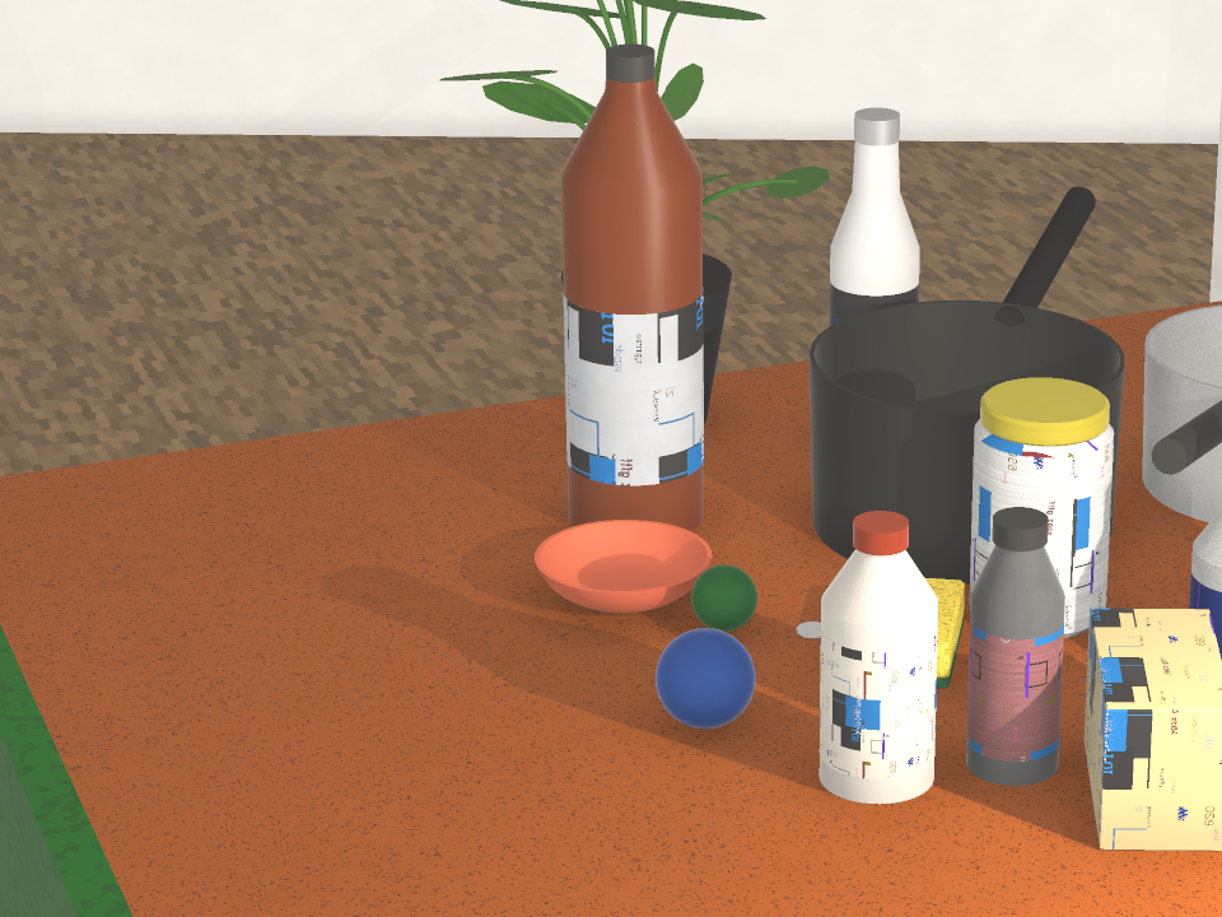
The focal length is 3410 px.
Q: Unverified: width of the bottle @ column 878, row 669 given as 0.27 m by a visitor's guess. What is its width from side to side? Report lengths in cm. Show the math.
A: Depth: about 183.5 cm
Opposite edges: (820, 657), (936, 657)
Size in pixels = 936 - 820 = 116 px
Physical size = depth * size in pixels / focal length = 183.5 * 116 / 3410 = 6.2 cm
